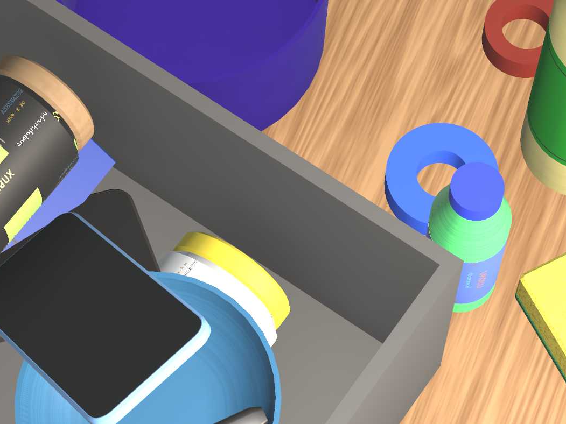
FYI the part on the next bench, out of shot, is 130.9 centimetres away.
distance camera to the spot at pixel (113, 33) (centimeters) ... 133.1
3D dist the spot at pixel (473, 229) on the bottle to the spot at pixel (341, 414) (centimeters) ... 15.8
